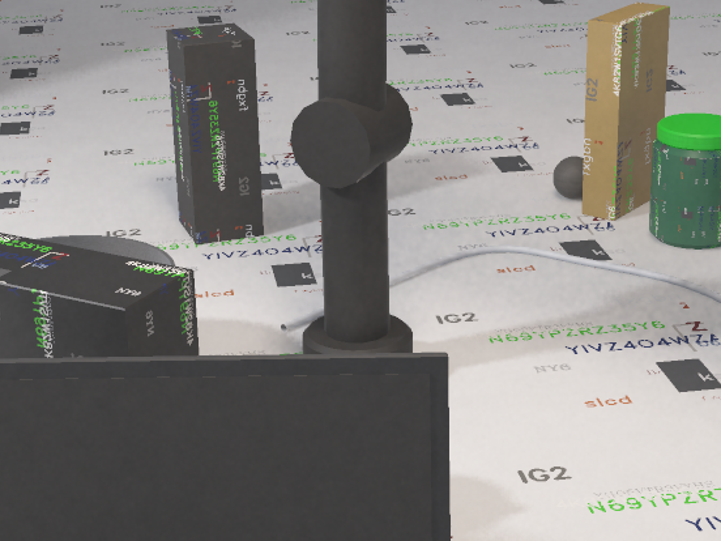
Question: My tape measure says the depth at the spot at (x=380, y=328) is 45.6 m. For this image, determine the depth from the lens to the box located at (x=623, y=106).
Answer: 57.2 inches

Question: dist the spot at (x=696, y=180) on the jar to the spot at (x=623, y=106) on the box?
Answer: 4.5 inches

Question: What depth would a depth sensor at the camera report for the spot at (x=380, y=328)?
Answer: 45.6 m can't be right. It looks like about 45.6 inches.

